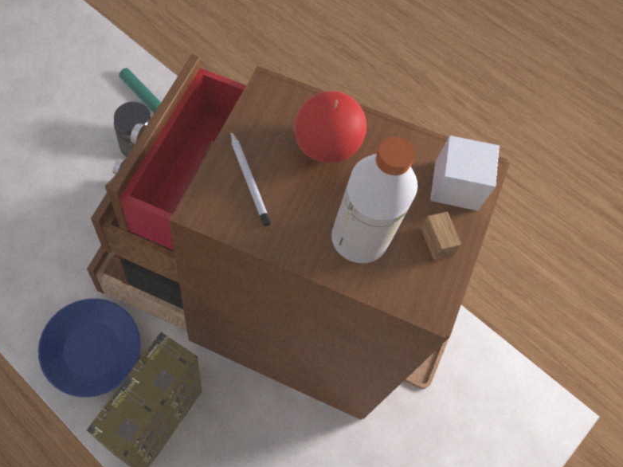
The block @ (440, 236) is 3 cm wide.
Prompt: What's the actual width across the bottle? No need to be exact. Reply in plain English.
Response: 6 cm wide.

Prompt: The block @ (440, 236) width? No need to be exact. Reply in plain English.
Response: 3 cm wide.

